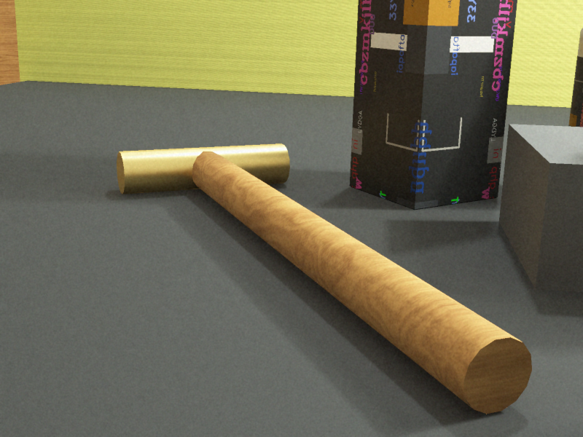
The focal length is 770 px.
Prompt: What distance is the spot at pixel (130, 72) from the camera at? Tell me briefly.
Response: Close to 109.2 centimeters.

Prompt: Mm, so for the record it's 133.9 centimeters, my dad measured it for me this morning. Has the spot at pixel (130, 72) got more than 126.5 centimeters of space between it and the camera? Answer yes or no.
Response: Yes

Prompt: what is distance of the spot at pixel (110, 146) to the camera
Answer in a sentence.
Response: The depth is 78.9 centimeters.

